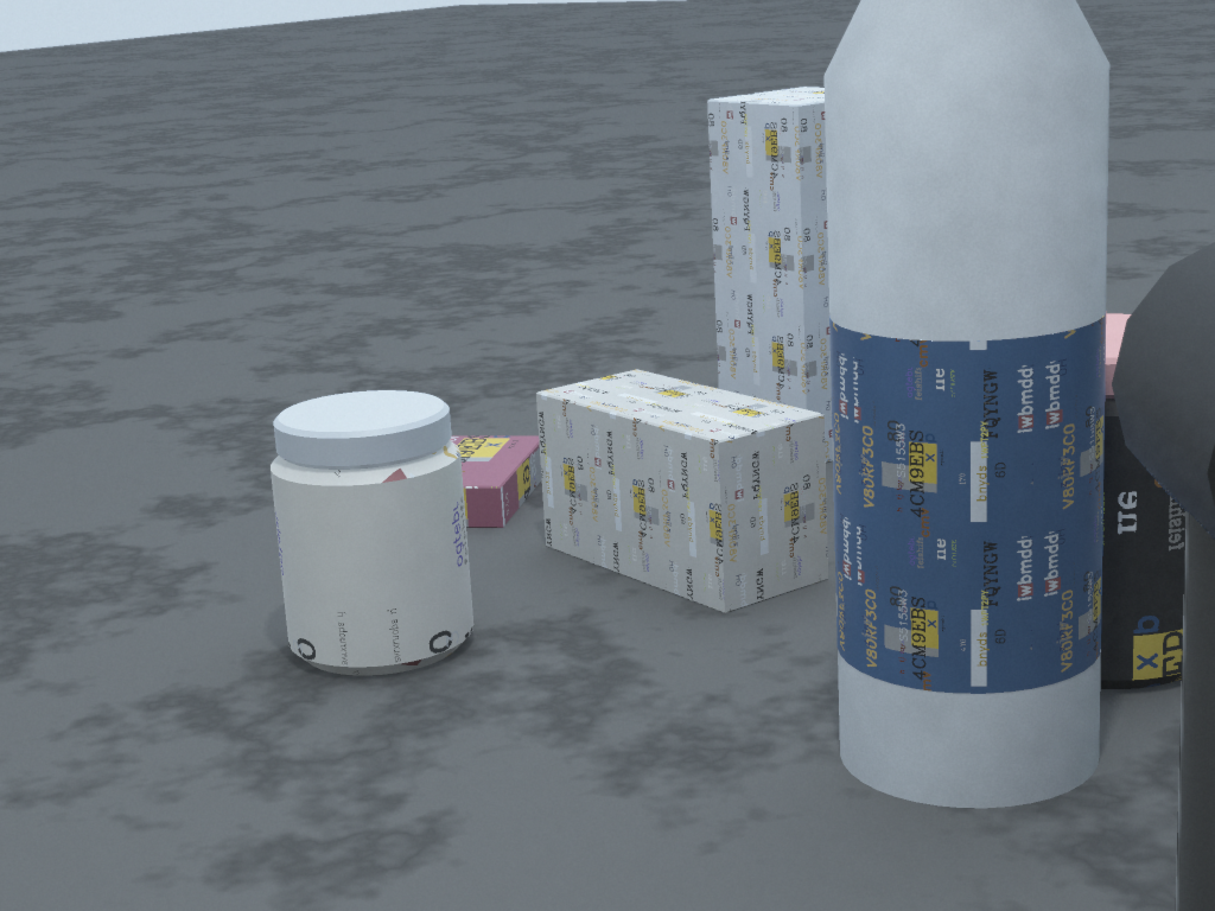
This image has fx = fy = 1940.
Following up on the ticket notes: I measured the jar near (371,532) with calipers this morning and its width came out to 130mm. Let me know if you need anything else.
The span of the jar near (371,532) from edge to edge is 130mm.
